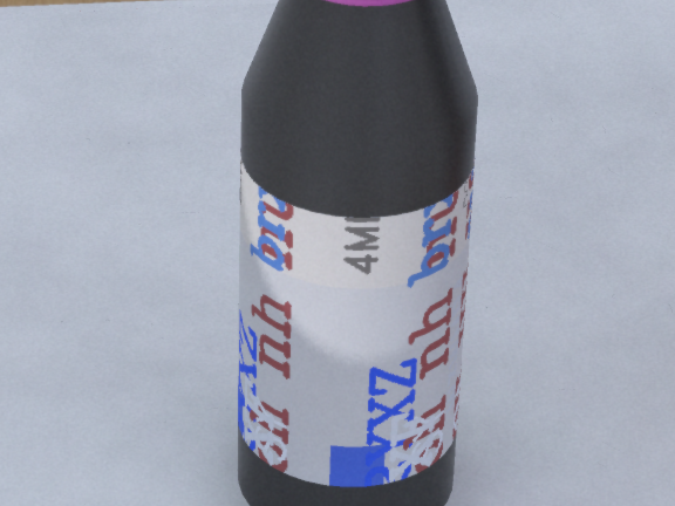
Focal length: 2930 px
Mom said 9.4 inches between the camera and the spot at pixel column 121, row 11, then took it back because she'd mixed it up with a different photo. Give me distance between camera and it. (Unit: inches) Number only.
30

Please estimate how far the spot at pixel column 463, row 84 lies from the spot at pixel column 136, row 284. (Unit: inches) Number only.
5.5

